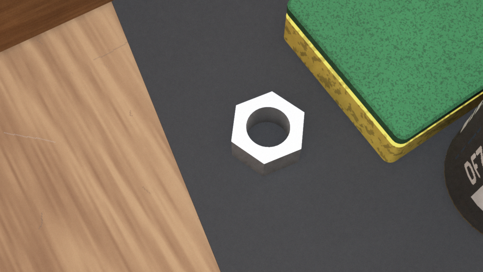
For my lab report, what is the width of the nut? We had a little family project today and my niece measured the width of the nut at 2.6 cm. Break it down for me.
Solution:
True size = 2.6 cm (your figure)
Answer: 2.6 cm
